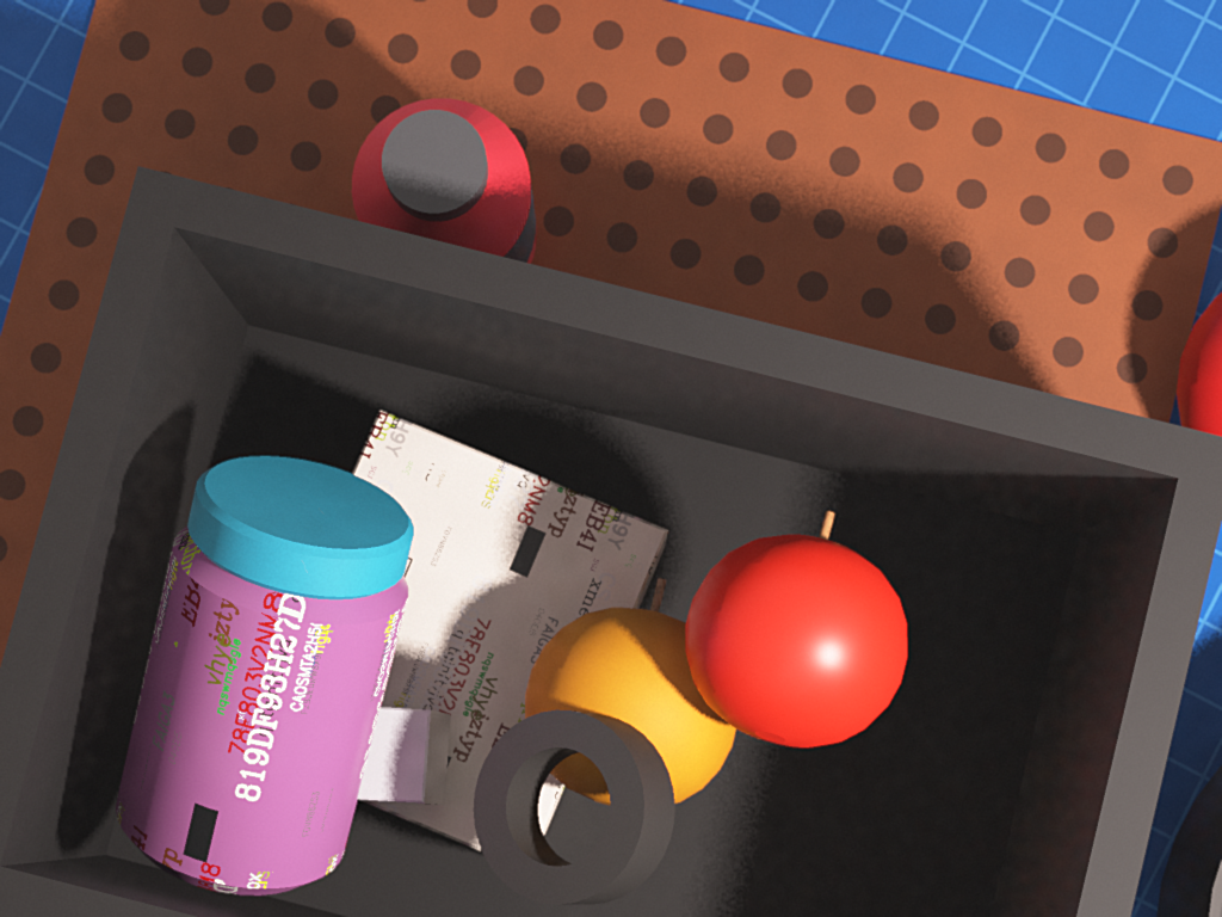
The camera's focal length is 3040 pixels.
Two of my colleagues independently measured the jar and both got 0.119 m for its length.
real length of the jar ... 0.119 m
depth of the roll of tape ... 0.836 m
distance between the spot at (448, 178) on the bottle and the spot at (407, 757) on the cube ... 0.165 m
